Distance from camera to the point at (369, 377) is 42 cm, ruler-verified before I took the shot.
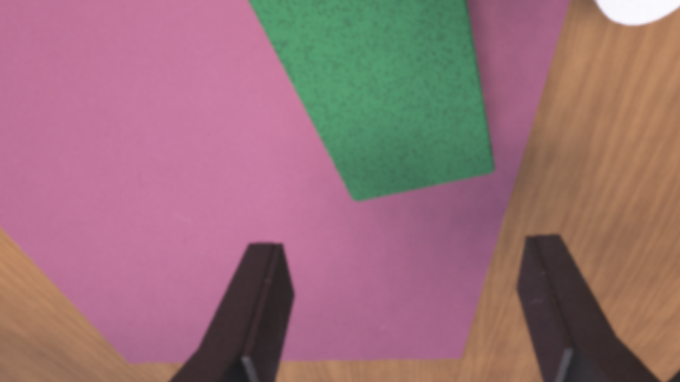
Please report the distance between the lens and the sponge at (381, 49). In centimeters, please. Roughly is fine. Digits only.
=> 15
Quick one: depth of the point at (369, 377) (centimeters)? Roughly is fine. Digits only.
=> 42
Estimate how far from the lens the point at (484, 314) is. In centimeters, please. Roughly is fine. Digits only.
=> 33
